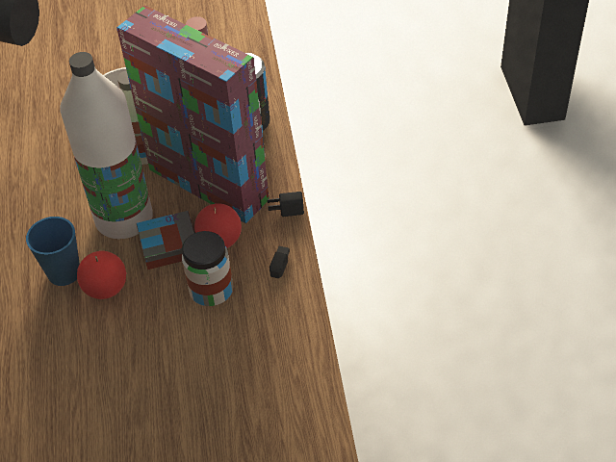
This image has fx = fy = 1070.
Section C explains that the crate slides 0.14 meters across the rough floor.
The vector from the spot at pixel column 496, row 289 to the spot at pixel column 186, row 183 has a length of 1.14 meters.
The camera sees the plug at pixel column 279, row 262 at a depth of 1.52 meters.
